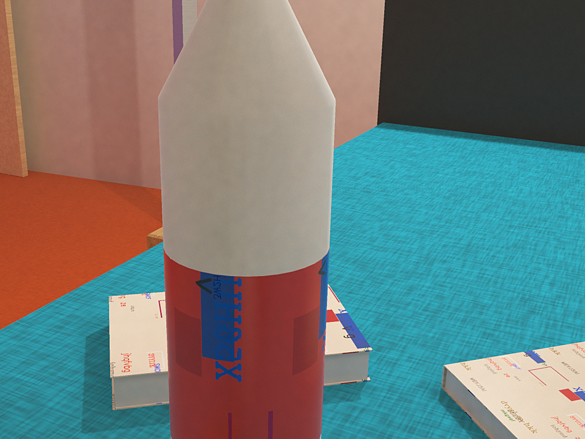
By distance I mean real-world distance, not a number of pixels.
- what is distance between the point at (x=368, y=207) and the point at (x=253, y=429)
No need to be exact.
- 58 cm
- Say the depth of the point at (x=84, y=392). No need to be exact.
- 53 cm
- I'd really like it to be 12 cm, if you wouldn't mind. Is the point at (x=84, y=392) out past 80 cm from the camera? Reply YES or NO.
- NO
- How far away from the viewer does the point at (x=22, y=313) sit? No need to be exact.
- 208 cm
